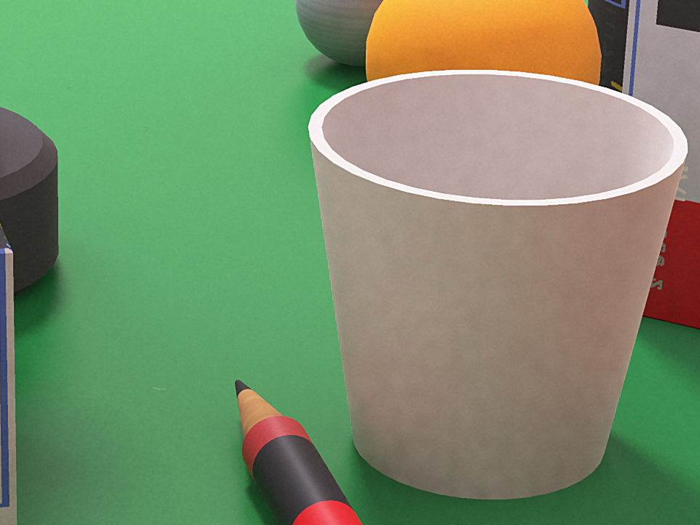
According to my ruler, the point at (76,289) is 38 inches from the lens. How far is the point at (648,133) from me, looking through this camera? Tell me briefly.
That's 33.4 inches.
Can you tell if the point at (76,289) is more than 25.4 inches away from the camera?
yes
